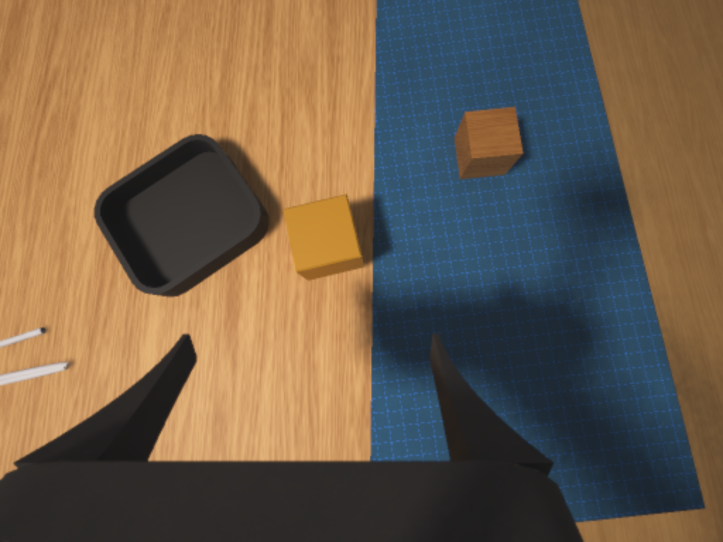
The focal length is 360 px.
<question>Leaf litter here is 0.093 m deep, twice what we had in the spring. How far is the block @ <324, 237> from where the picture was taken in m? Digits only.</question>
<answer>0.247</answer>
